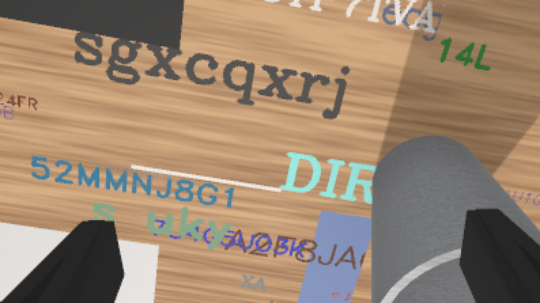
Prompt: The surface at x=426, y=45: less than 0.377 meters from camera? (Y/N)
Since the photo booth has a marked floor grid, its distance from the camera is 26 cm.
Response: Y

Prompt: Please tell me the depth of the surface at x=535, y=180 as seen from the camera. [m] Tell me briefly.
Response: The distance from the camera to the surface at x=535, y=180 is 0.291 meters.

